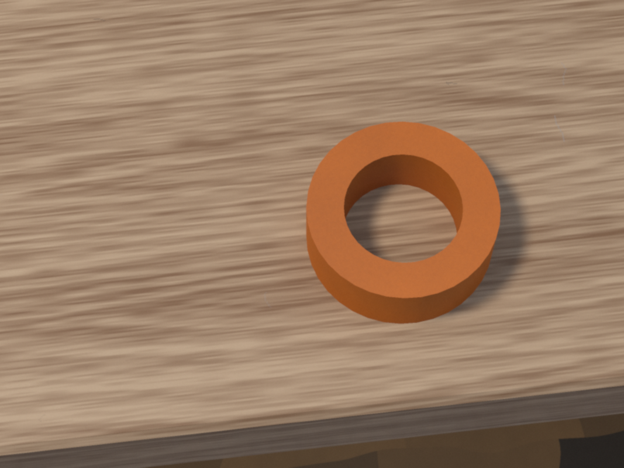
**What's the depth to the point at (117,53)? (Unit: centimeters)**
roughly 49.4 centimetres

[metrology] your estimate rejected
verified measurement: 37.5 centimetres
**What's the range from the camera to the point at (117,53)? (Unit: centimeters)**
37.5 centimetres

